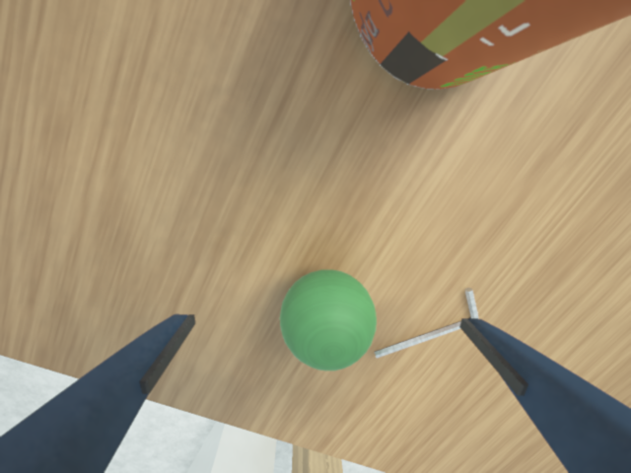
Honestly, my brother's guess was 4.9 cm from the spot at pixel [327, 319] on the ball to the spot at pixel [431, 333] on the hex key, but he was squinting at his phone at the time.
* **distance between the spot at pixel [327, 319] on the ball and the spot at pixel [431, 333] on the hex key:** 8.5 cm
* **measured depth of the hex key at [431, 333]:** 14.5 cm
